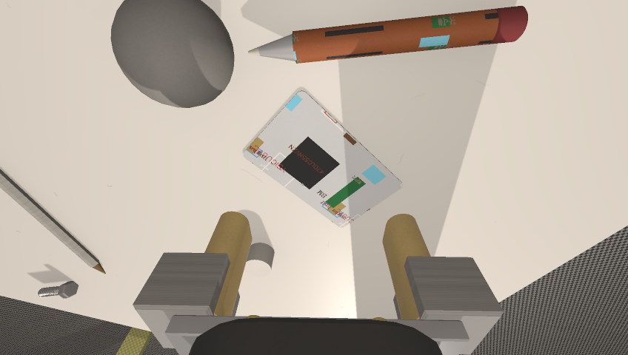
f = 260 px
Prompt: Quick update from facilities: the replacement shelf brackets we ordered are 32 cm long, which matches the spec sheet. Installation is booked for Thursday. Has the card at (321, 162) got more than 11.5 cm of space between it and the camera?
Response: yes

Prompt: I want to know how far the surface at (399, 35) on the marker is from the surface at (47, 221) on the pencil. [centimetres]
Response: 25.6

